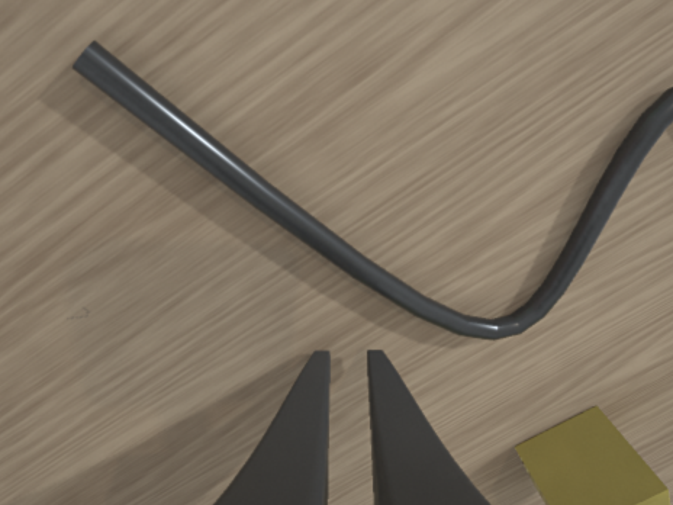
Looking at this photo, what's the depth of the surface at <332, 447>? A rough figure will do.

Its depth is about 0.17 metres.

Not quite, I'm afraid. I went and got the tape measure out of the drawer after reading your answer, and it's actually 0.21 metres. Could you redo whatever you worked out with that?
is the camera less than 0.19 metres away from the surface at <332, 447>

Nope.

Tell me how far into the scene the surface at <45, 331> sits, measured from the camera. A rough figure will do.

Depth: 0.15 metres.

